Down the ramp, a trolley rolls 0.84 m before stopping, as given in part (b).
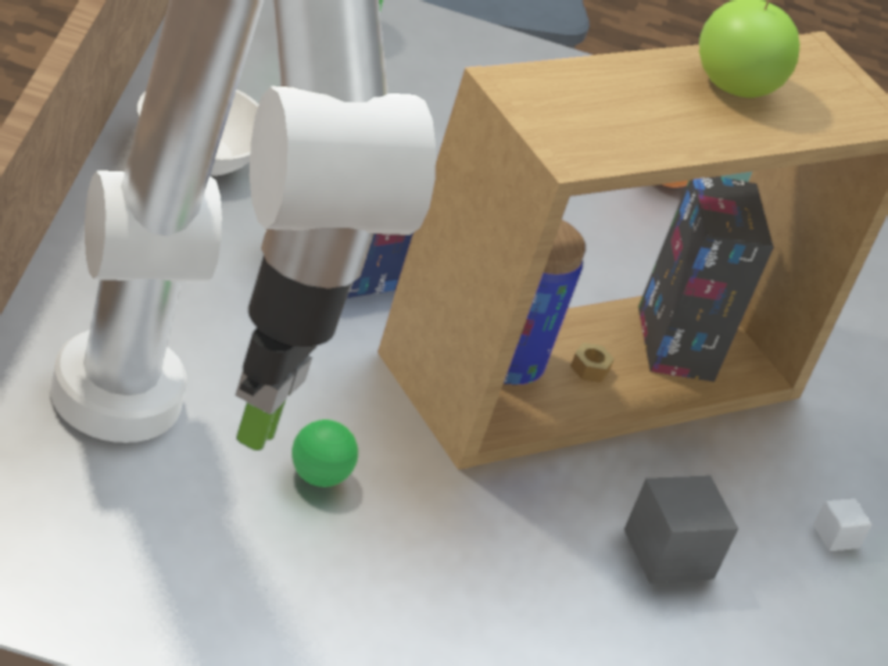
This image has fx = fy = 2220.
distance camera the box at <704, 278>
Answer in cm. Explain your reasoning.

True span ~ 18.7 cm
Endpoints: (667, 373), (743, 182)
Apparent span = sqrt((743 - 667)**2 + (373 - 182)**2) = 206 px
Distance from the camera = focal length * true span / apparent span = 2220 * 18.7 / 206 = 201.5 cm
